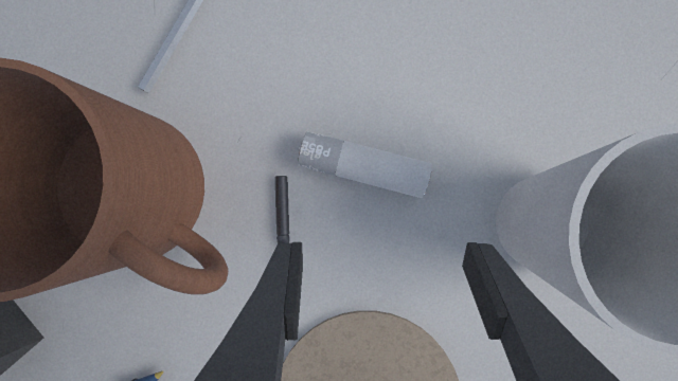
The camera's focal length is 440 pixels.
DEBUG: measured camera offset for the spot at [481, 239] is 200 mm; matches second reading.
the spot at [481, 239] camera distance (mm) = 200
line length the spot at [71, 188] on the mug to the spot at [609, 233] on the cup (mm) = 236
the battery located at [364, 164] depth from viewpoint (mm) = 186
